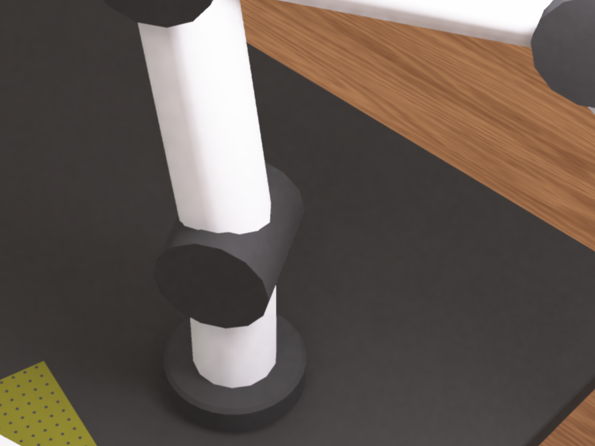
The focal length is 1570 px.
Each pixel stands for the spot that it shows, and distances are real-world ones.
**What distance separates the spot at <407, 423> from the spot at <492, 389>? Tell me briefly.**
Just about 93 mm.

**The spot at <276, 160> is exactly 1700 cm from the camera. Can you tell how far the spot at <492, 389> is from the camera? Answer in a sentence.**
I'd estimate 1509 mm.

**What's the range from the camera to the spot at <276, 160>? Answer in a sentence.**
That 1700 cm doesn't fit this picture. I'd estimate 1728 mm.

